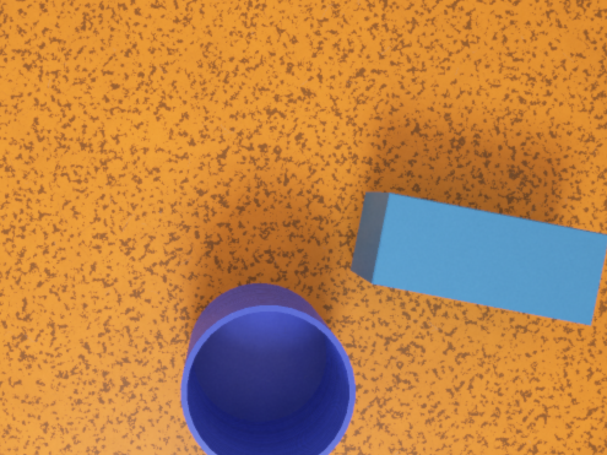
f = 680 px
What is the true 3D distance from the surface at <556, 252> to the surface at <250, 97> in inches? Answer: 7.4 inches
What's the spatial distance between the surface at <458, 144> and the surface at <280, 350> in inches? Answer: 6.5 inches
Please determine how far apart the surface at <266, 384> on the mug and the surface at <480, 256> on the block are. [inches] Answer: 5.8 inches
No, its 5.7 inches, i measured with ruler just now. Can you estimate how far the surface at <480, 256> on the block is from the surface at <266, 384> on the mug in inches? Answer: 5.7 inches
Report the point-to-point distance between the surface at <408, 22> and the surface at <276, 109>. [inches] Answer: 3.7 inches
